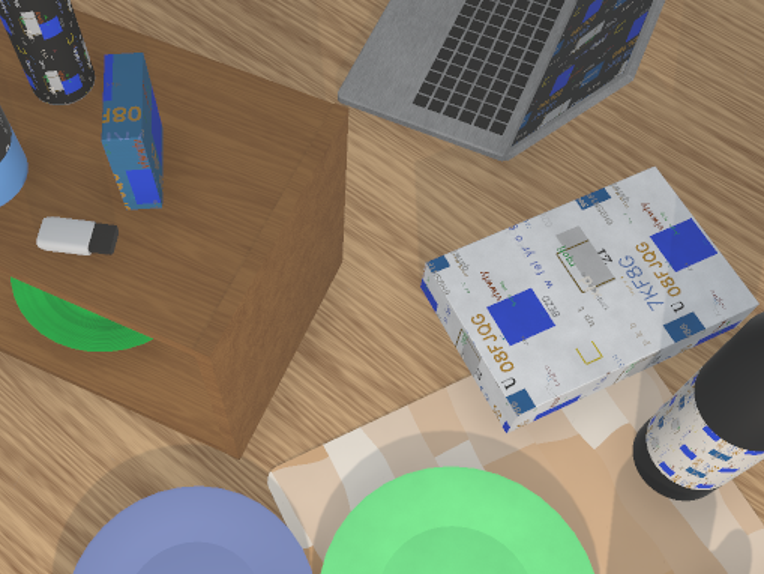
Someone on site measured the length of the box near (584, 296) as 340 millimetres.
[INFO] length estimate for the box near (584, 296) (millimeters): 340
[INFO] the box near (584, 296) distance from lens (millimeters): 1042
